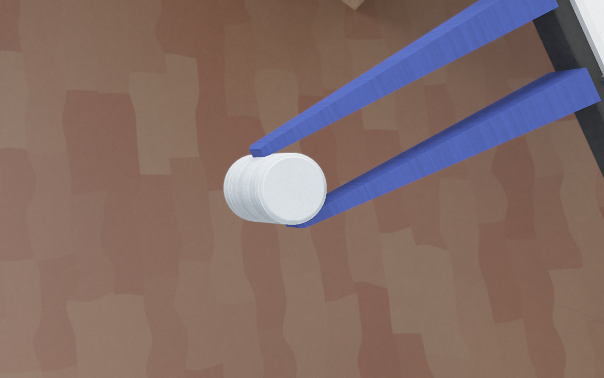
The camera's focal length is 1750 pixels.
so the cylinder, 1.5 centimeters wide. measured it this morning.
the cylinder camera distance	37.7 centimeters.
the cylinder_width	1.5 centimeters.
